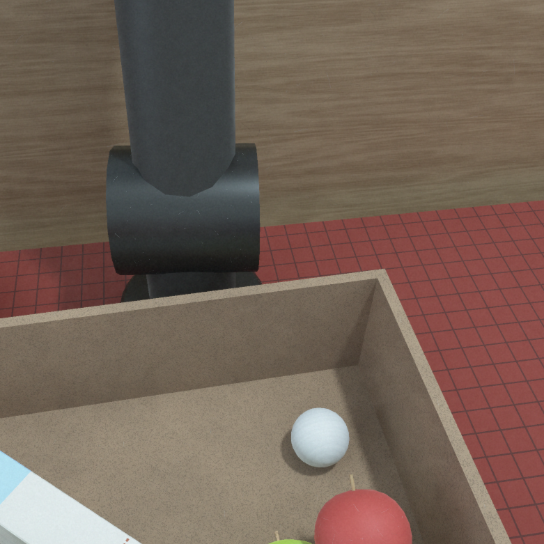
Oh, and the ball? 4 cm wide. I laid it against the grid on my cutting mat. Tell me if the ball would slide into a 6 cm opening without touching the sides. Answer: yes
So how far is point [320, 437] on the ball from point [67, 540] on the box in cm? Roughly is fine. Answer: ~18 cm
